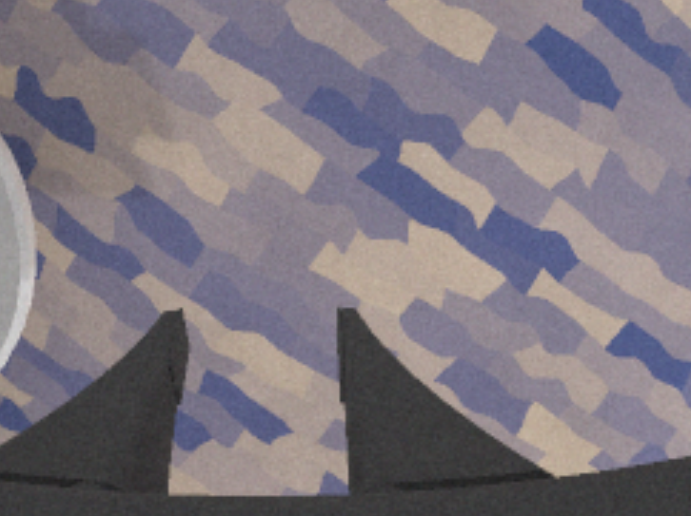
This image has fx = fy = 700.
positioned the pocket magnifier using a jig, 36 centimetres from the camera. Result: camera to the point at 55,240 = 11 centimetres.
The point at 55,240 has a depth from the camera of 11 centimetres.
